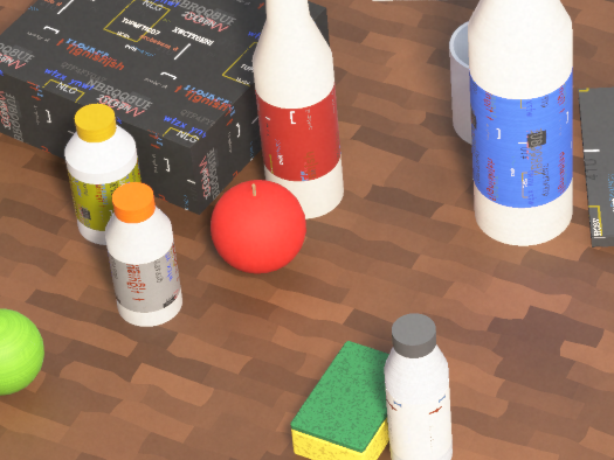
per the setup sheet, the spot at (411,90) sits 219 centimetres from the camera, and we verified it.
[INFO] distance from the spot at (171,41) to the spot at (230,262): 21 centimetres
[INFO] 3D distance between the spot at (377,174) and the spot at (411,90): 10 centimetres
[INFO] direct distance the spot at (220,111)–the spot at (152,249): 16 centimetres
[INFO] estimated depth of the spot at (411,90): 219 centimetres
